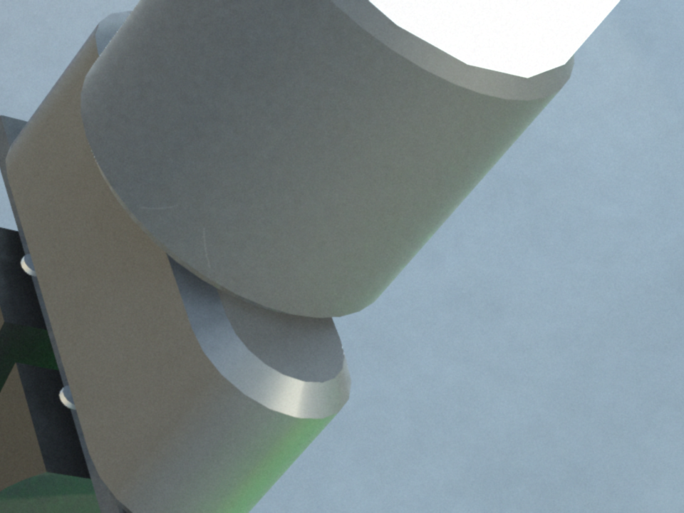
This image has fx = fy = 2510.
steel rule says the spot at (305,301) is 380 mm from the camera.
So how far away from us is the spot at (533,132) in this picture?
2025 mm
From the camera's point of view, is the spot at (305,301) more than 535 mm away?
No
